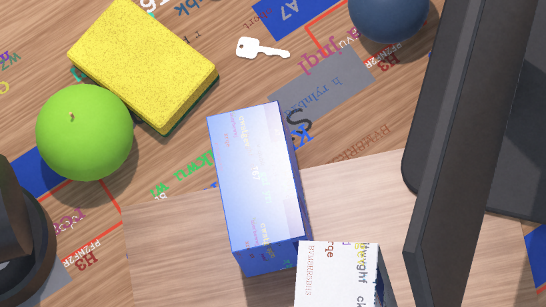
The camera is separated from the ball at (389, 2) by 144.2 cm.
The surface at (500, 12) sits 111.6 cm from the camera.
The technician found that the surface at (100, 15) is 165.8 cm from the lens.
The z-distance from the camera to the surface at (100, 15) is 165.8 cm.
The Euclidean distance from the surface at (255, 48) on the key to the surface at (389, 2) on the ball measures 14.8 cm.
